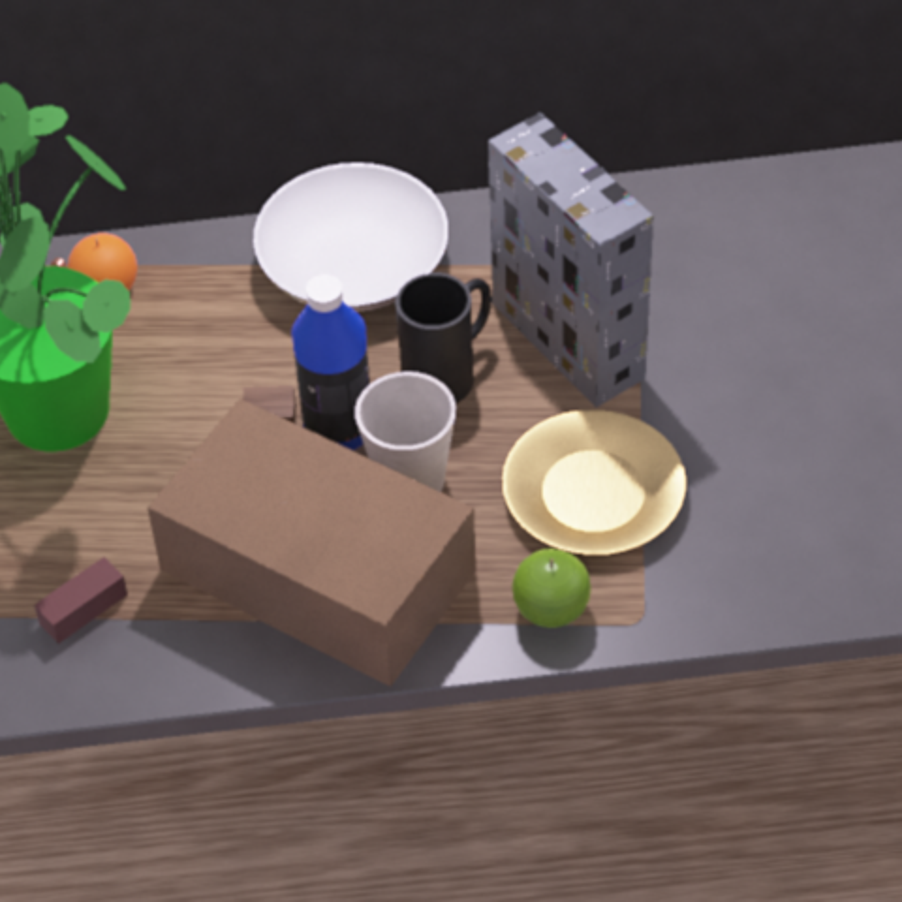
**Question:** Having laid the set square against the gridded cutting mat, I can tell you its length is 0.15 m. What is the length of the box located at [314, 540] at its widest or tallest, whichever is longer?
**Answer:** 0.25 m

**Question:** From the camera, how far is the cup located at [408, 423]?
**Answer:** 2.16 m

